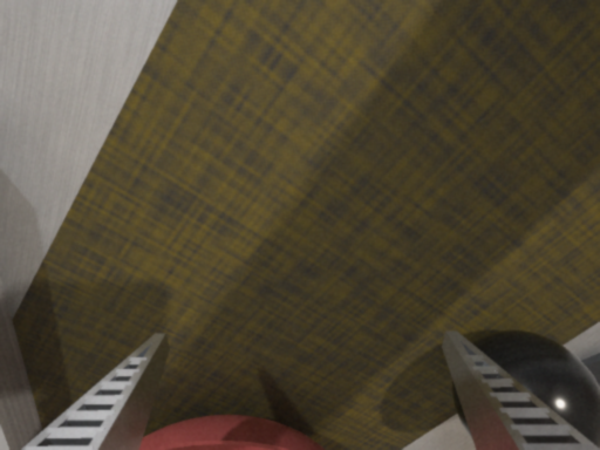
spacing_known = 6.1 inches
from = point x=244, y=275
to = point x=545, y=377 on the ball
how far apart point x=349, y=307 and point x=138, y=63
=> 6.3 inches
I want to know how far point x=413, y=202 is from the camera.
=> 7.1 inches
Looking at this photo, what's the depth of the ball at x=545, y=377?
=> 6.9 inches
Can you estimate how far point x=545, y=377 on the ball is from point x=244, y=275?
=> 6.1 inches
